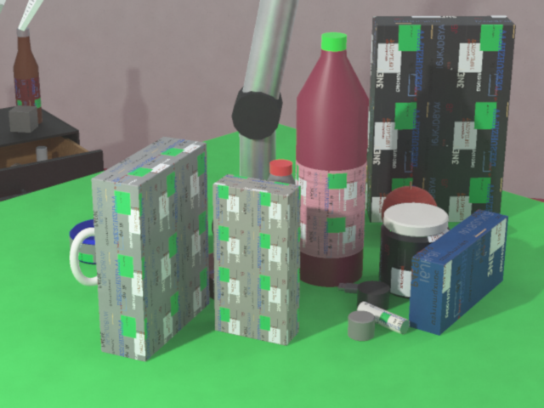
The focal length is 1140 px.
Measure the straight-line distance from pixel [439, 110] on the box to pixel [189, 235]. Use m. ~0.45 meters
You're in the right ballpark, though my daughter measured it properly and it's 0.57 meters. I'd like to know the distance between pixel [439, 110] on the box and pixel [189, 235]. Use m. 0.57 meters
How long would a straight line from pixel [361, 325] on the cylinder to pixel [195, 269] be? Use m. ~0.26 meters
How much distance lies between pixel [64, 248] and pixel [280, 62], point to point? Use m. ~0.49 meters
